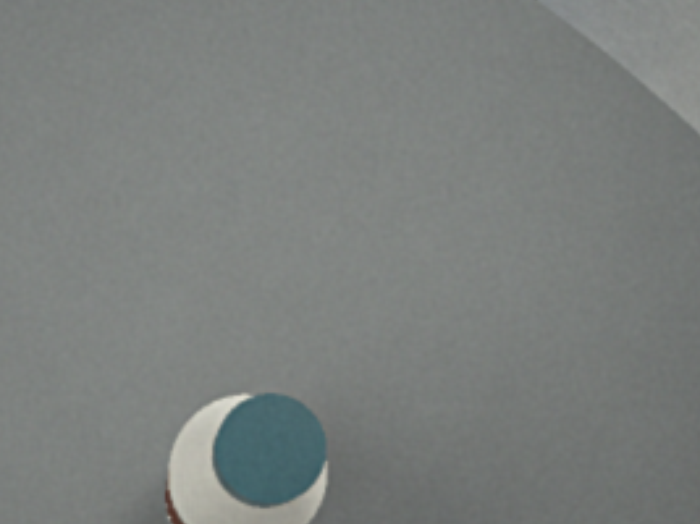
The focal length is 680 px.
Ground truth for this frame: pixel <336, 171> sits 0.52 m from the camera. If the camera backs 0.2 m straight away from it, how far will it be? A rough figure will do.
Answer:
0.72 m
